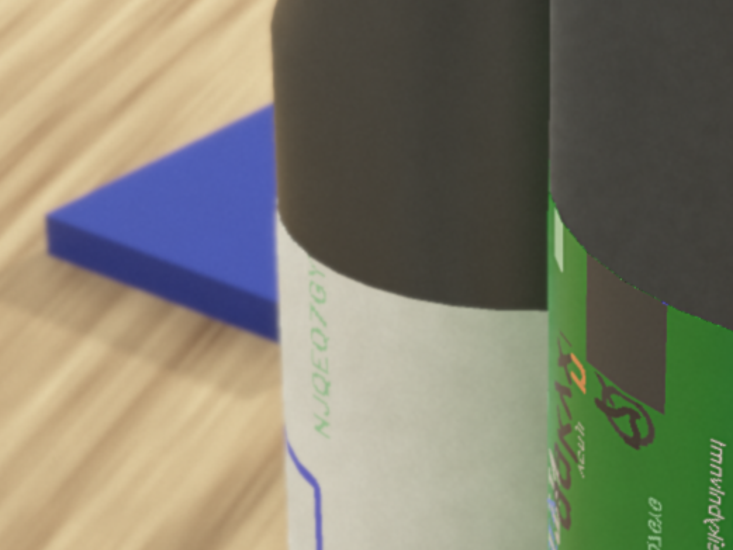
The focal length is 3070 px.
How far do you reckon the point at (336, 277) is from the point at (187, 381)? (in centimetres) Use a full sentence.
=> The segment joining the point at (336, 277) and the point at (187, 381) has a length of 21.7 cm.
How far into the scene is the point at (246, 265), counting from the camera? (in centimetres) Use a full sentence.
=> The range from the camera to the point at (246, 265) is 58.6 cm.
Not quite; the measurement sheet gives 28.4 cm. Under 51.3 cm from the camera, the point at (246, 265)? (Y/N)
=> Y
